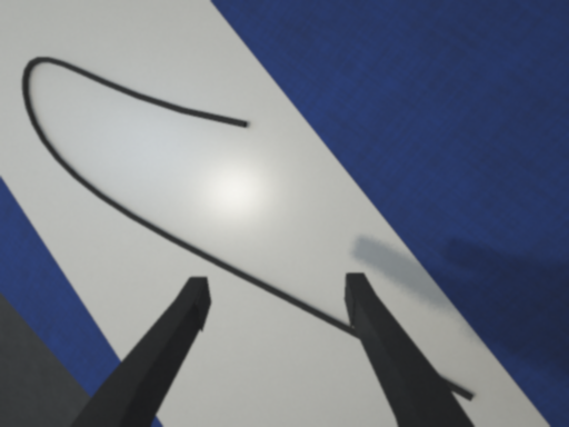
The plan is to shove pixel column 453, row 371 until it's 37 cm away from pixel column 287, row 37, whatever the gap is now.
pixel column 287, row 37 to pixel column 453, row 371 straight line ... 27 cm.
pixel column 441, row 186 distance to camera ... 22 cm.
